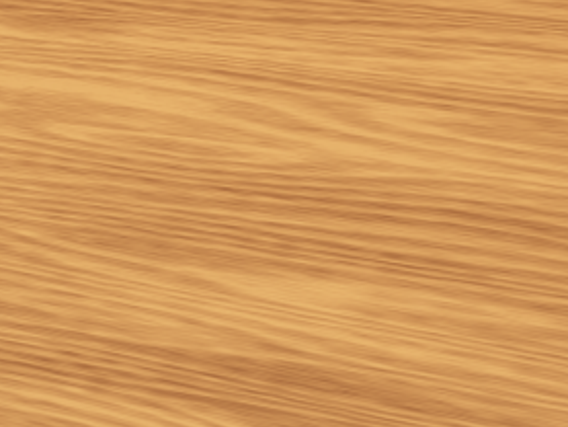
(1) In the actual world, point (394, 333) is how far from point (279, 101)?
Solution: Approx. 4.5 in.
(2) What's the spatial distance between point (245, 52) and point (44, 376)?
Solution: Approx. 6 in.
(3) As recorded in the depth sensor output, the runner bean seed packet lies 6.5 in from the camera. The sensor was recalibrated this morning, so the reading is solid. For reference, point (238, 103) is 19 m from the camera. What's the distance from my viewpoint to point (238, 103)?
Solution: About 19.4 in, going by the photo. Is 19 m a typo?
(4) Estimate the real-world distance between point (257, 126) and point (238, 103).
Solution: Approx. 0.6 in.
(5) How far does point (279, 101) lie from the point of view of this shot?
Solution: Approx. 19.2 in.
